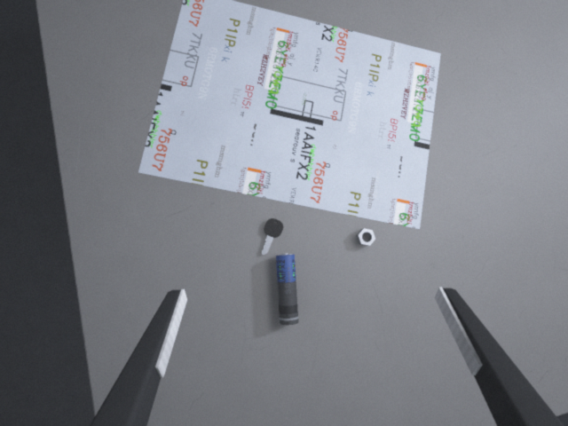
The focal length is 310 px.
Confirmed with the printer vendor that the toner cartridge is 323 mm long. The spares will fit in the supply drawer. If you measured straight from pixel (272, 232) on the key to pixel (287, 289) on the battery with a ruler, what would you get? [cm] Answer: It's about 5.8 centimeters.
